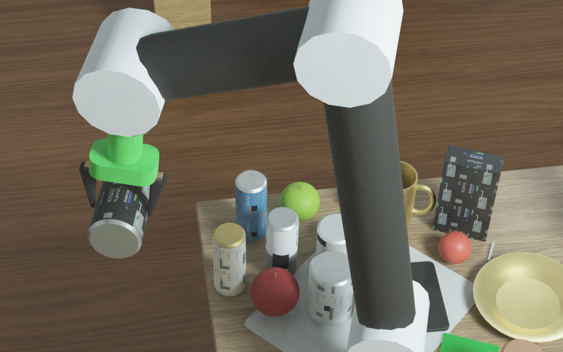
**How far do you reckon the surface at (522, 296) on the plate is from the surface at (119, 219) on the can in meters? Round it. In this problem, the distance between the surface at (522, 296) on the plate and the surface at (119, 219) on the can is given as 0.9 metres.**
0.9

